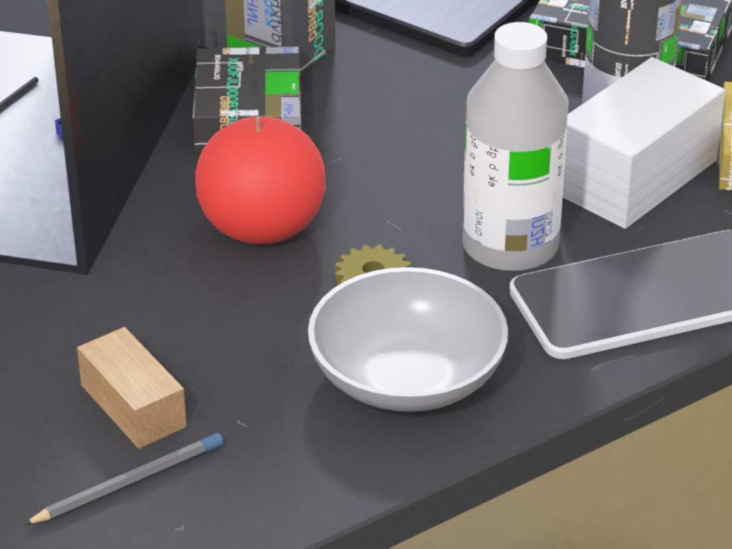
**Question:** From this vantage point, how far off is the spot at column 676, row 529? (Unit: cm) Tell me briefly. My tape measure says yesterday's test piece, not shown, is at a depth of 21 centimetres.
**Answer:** The spot at column 676, row 529 sits 196.5 centimetres from the camera.

